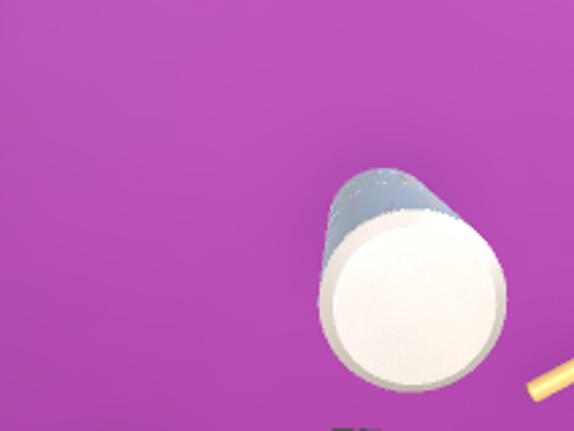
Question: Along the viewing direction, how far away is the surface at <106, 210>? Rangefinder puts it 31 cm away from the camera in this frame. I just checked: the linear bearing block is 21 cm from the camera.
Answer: 31 cm

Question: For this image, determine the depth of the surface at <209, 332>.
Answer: 31.6 cm

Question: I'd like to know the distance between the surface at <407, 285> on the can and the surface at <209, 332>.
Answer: 17.2 cm

